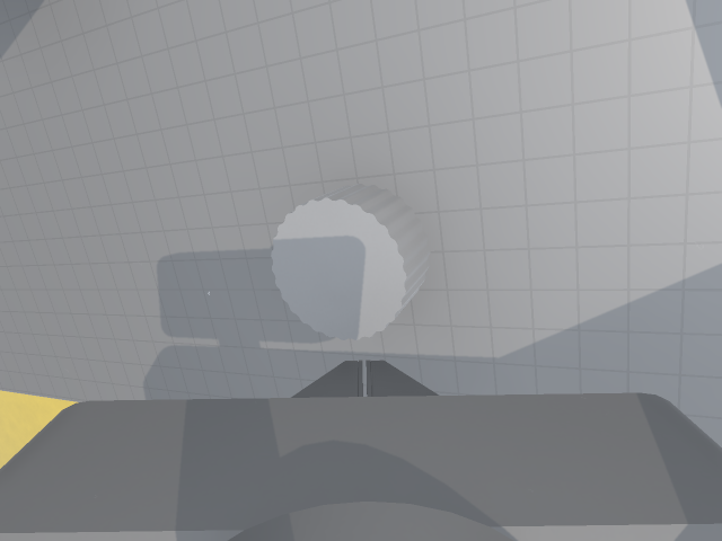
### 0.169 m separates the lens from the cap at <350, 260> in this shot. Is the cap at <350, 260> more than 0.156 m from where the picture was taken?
yes

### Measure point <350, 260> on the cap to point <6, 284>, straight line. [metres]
0.262 m

